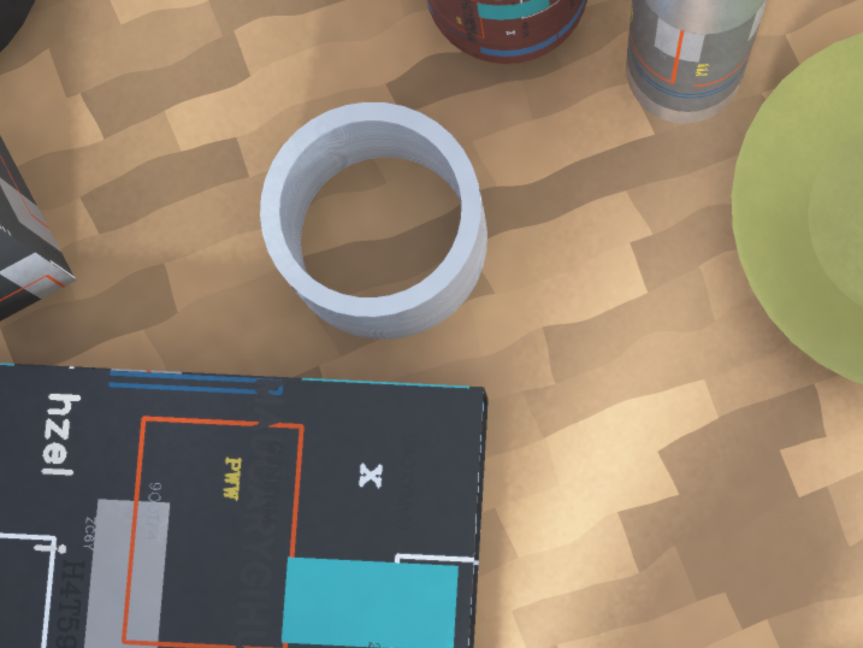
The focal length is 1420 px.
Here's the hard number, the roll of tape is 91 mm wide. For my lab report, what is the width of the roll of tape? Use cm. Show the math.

Actual size ≈ 9.1 cm (your figure)
Answer: 9.1 cm
